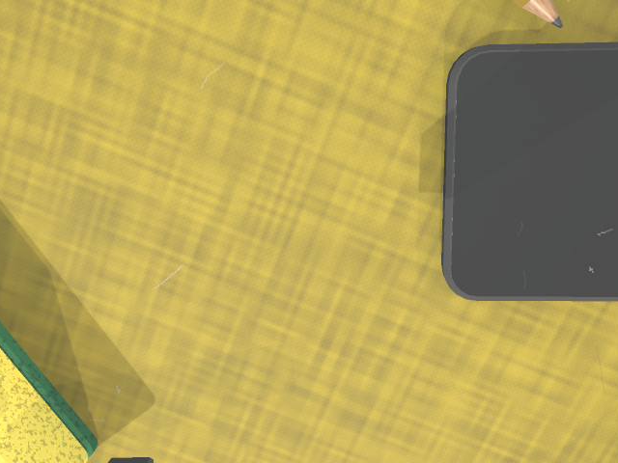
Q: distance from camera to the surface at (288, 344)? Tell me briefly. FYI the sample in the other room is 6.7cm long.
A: Its depth is about 18.1cm.
